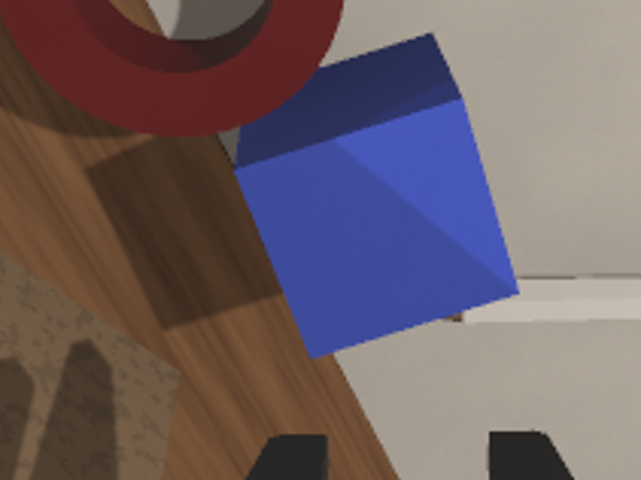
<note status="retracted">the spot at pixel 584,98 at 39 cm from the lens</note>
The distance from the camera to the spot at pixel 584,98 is 18.7 cm.
